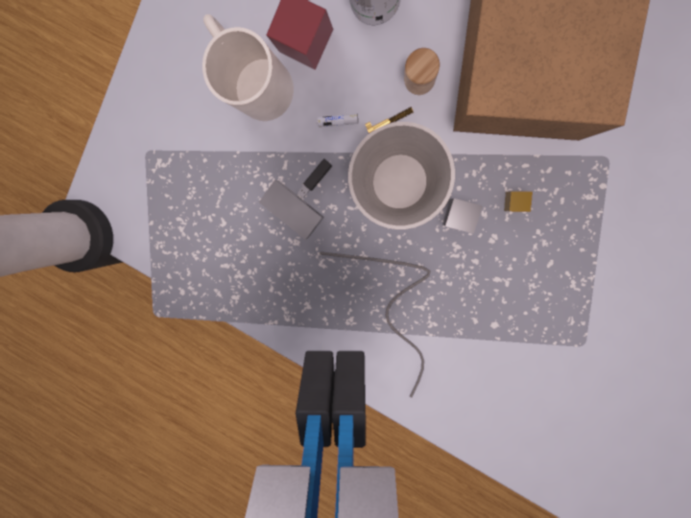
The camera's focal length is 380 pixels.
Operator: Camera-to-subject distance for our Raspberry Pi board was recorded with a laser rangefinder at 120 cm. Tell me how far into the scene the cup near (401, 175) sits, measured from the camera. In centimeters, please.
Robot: 41.6 cm
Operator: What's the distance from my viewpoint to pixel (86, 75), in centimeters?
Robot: 111.9 cm
